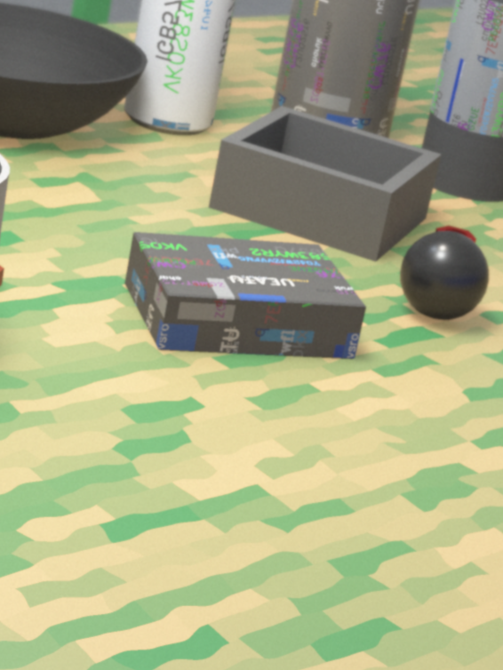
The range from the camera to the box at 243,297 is 80 centimetres.
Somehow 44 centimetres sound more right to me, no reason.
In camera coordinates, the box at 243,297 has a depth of 80 centimetres.
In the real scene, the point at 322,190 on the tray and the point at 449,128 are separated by 14 centimetres, point to point.
